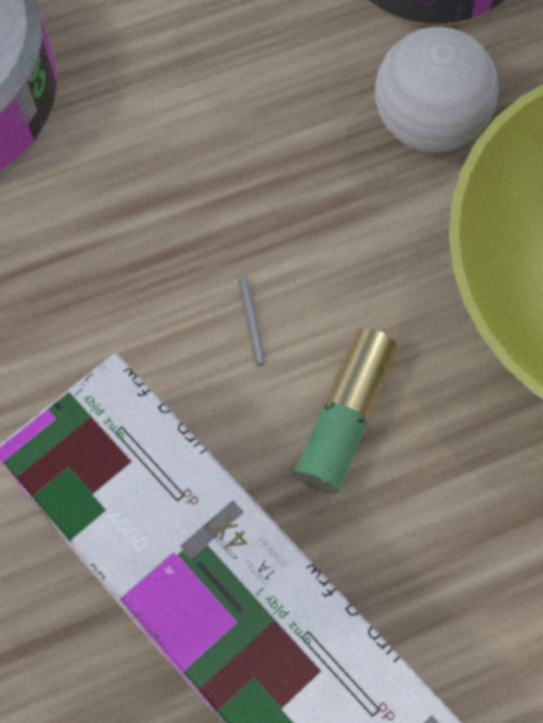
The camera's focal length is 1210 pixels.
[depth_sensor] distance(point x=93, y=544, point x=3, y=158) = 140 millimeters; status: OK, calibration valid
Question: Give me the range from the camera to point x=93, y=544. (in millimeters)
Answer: 305

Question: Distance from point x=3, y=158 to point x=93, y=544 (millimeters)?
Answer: 140

